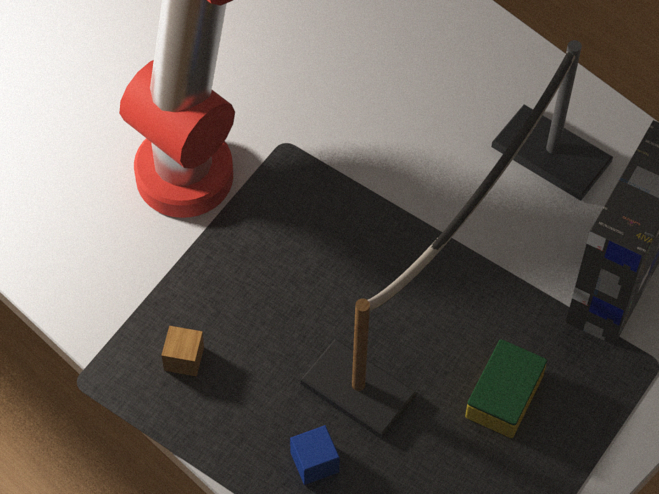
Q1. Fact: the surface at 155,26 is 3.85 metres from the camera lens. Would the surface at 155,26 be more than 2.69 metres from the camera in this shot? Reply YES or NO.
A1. YES.

